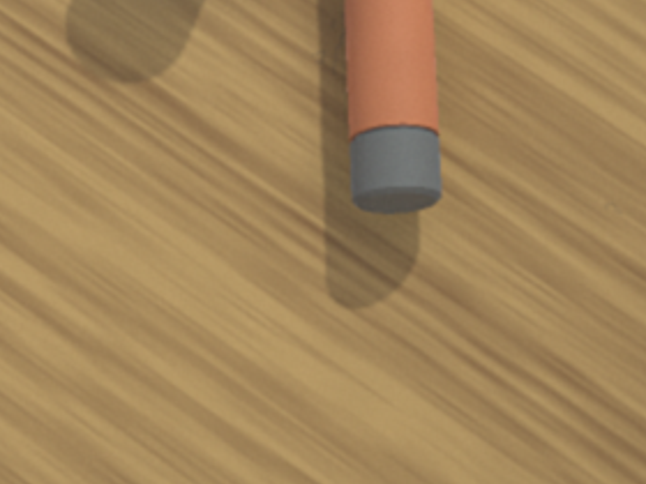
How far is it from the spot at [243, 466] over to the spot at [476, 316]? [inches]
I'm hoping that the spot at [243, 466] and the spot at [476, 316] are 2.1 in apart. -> 2.2
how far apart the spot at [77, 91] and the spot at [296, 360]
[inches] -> 2.8
